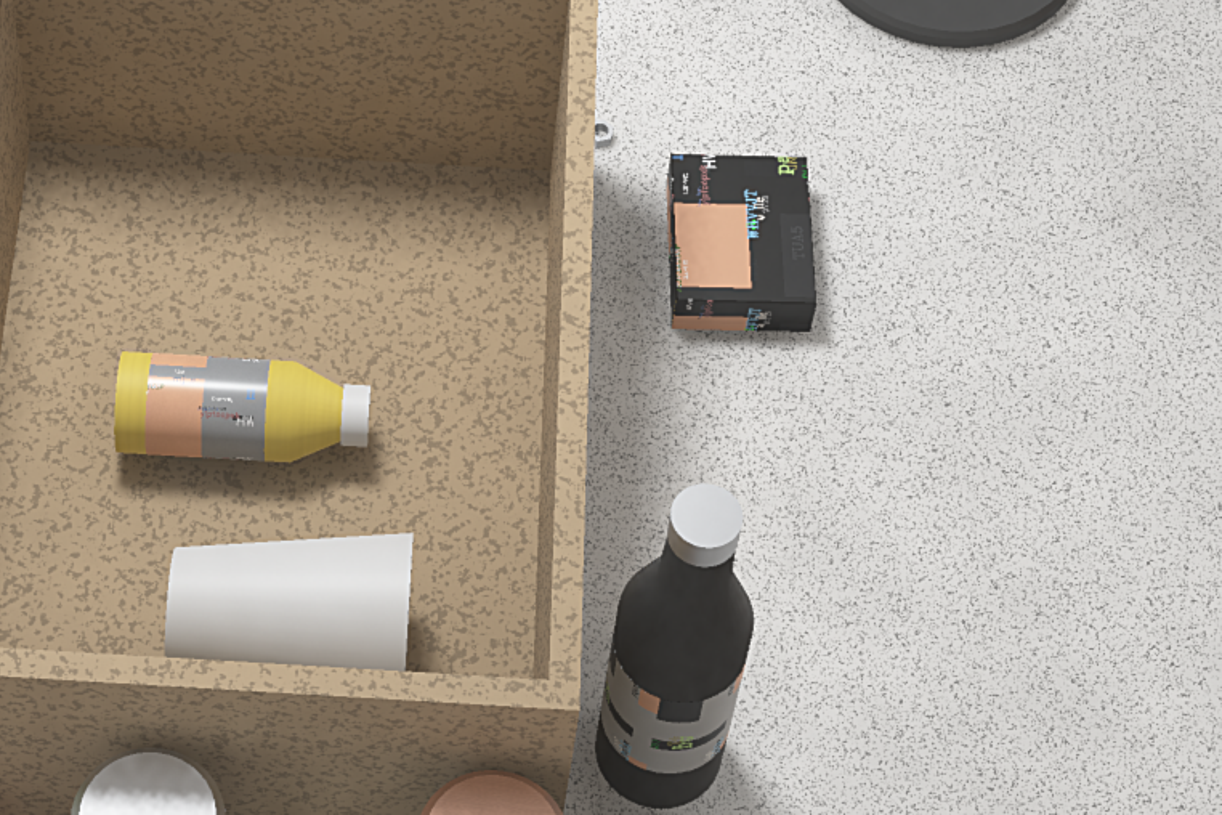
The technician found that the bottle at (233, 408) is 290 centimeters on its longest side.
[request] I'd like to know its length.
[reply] I think there's been a mix-up: it looks like 12 centimeters, not 290 centimeters.
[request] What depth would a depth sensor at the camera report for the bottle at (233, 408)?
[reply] about 162 centimeters
